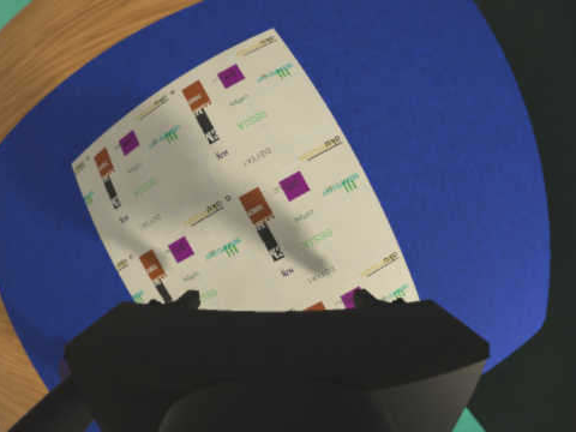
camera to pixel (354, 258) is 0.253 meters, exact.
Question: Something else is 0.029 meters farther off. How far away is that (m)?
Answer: Going by the figure you gave, it's 0.282 meters.

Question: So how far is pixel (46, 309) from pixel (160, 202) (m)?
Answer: It comes to 0.289 meters.

